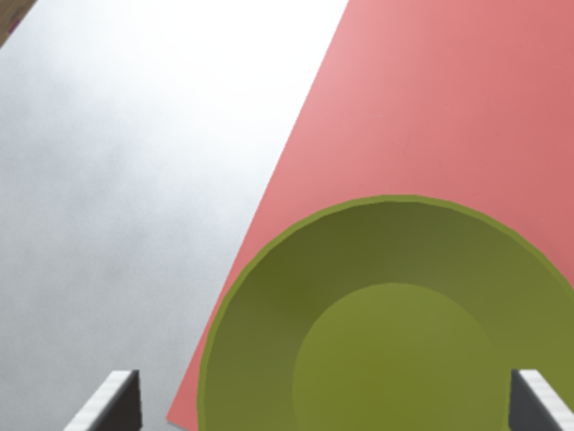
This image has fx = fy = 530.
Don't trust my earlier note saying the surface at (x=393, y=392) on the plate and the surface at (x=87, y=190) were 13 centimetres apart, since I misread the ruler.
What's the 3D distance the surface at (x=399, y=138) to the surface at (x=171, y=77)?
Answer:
11.7 centimetres.
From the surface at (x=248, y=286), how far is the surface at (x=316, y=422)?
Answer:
6.2 centimetres.
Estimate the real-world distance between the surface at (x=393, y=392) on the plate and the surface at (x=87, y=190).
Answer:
16.8 centimetres.
